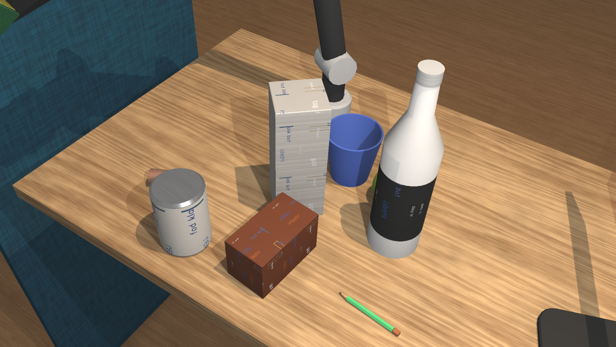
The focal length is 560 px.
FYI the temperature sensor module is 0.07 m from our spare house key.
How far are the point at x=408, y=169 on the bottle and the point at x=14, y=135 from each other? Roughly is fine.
Just about 0.75 m.
